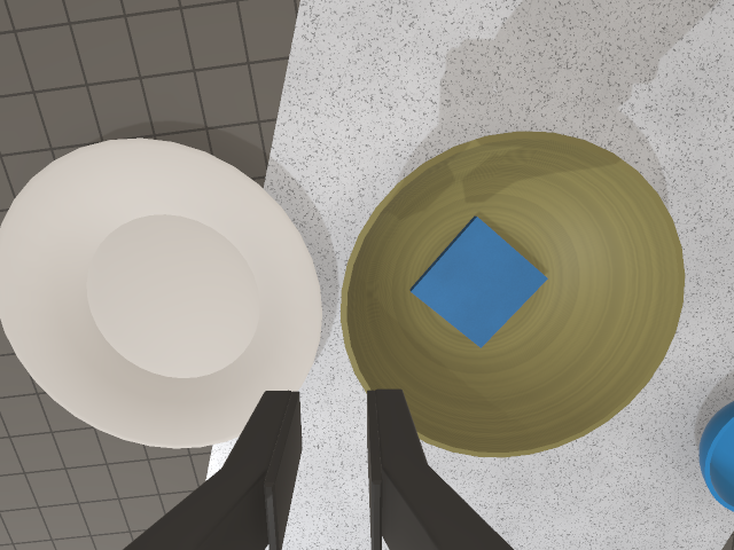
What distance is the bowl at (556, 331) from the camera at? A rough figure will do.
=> Approximately 9 in
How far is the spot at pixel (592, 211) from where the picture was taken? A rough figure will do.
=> Approximately 8 in
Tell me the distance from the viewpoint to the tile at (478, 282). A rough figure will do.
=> Approximately 9 in
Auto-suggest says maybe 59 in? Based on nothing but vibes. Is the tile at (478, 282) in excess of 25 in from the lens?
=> No
